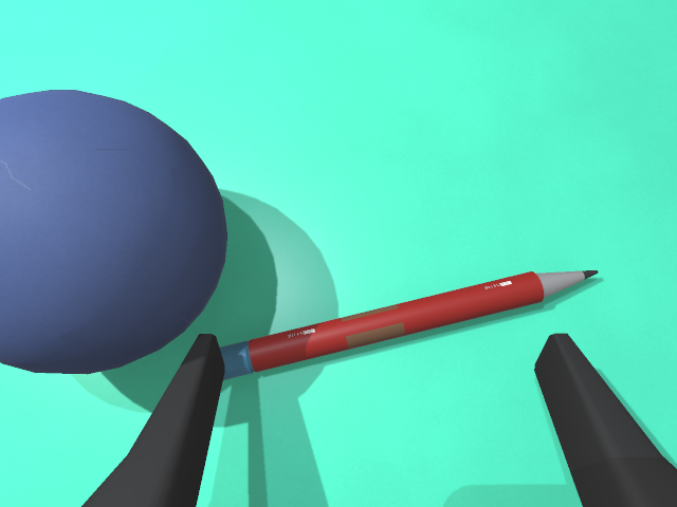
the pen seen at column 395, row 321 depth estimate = 0.127 m
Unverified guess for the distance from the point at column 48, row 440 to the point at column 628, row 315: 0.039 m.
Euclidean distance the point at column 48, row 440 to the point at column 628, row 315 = 0.173 m
